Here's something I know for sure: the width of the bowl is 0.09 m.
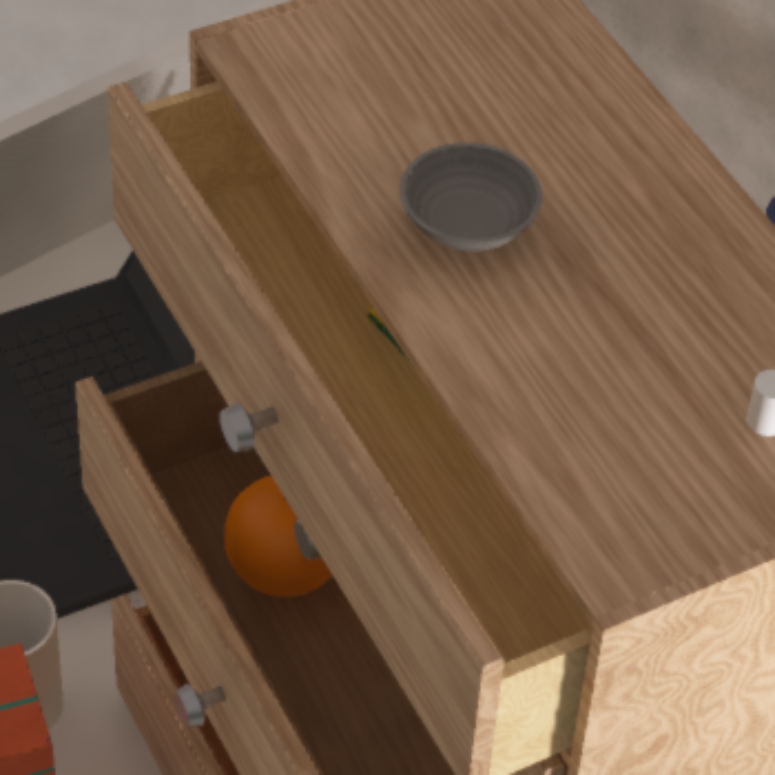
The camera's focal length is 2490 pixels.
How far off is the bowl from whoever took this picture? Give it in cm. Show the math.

Actual size = 9.0 cm (from the question)
Endpoints: (427, 151), (513, 237)
Size in pixels = √((513 - 427)² + (237 - 151)²) = 122 px
Distance from the camera = focal length × actual size / size in pixels = 2490 × 9.0 / 122 = 183.7 cm
